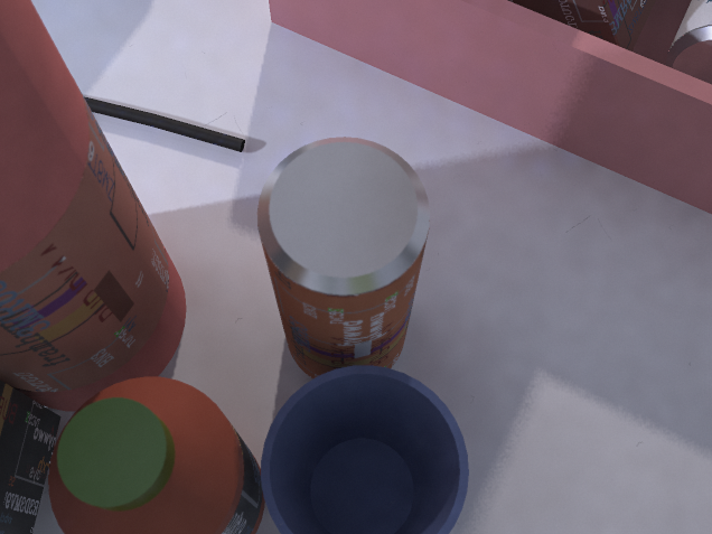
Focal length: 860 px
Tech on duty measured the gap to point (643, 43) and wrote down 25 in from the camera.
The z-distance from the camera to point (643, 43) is 25 in.
